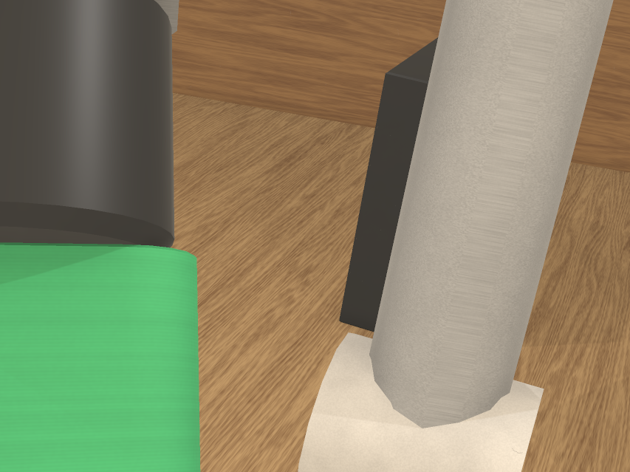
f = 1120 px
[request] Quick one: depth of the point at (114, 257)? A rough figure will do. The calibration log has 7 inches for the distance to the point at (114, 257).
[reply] 7 inches
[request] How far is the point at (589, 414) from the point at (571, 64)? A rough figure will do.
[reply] 80 inches
